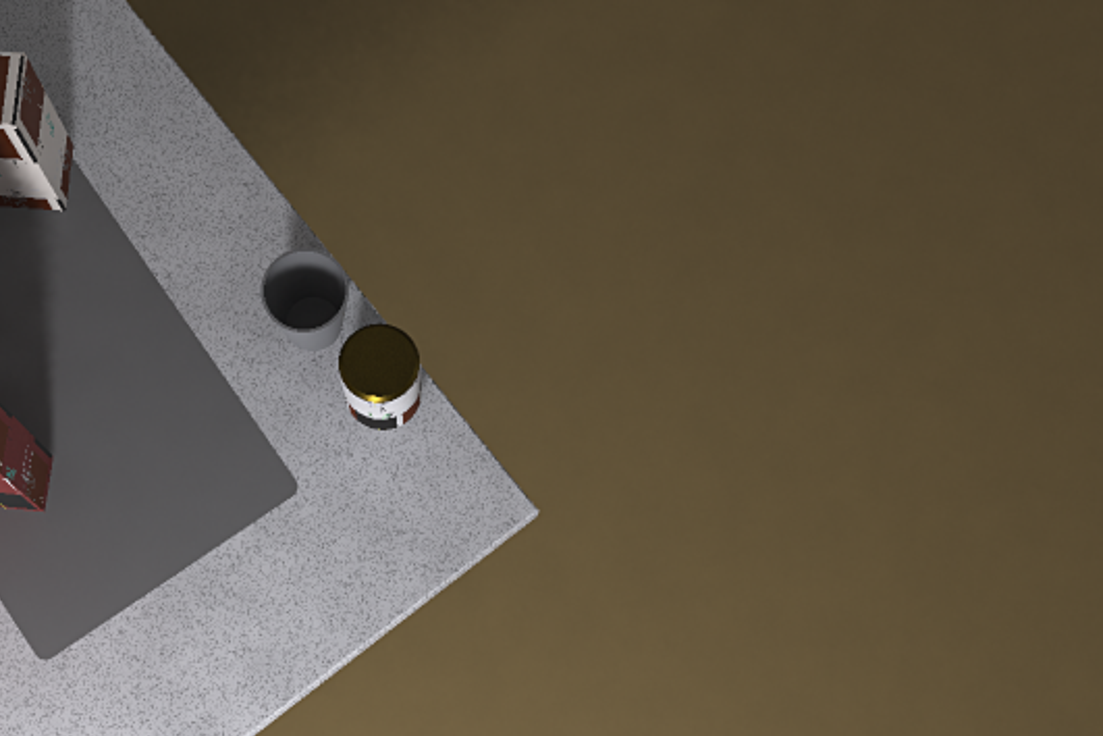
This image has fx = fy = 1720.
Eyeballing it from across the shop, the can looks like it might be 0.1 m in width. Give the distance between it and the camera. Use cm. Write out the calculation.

Real span ≈ 7.1 cm
Endpoints: (341, 377), (420, 377)
Span in the image = 420 - 341 = 79 px
Depth = focal length × real span / span in the image = 1720 × 7.1 / 79 = 154.6 cm
